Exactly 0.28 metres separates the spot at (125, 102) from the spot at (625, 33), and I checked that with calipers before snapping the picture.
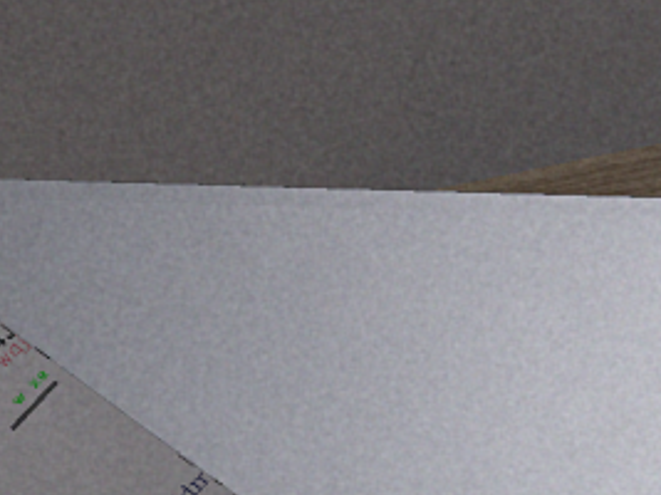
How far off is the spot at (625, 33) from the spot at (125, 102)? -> Based on your figure, 0.28 metres.
